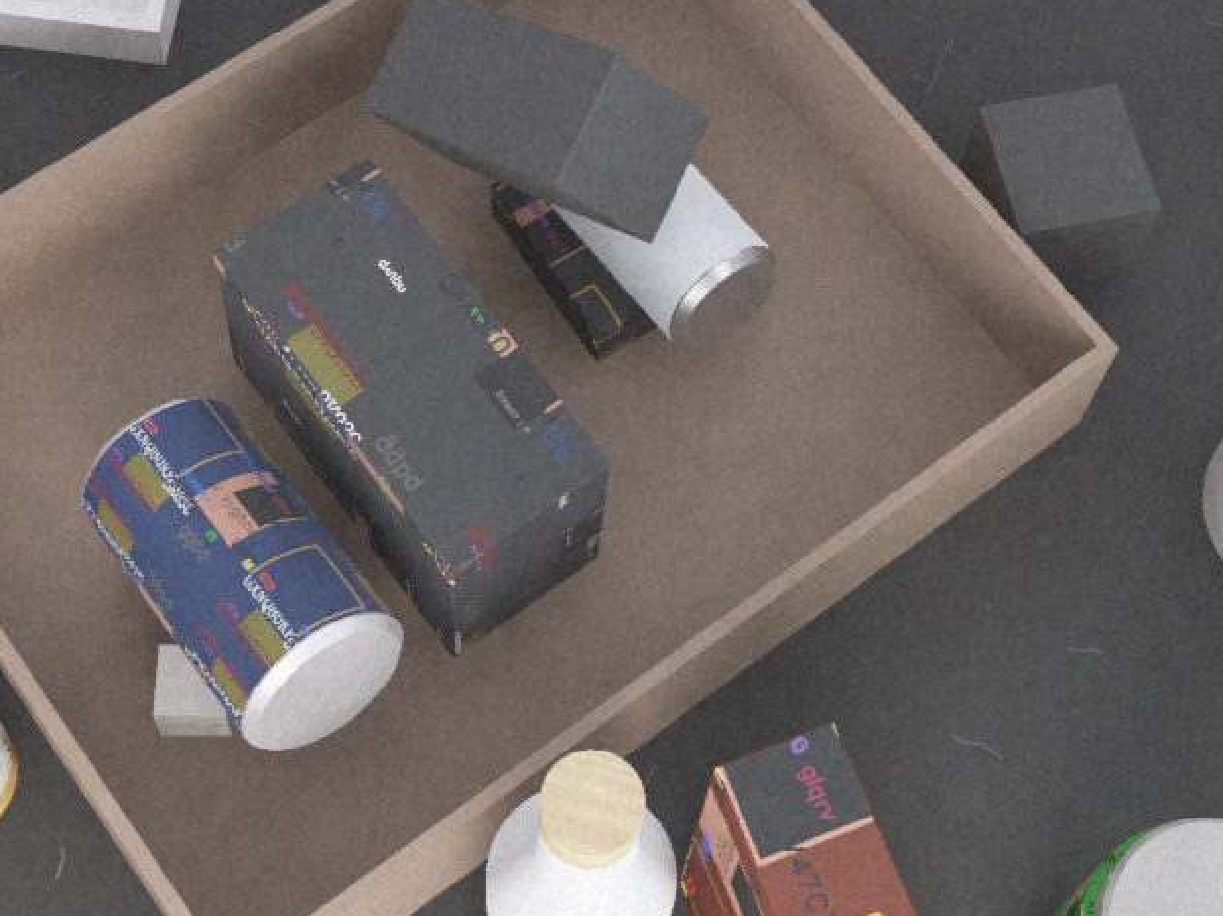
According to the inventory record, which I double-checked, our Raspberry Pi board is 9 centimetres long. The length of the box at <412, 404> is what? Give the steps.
Distance from the camera ≈ 95.4 cm
Edges: (276, 213), (552, 588)
Apparent span = sqrt((552 - 276)^2 + (588 - 213)^2) = 466 px
Focal length ≈ 2560 px
Physical span = distance from the camera * apparent span / focal length = 95.4 * 466 / 2560 = 17.4 cm
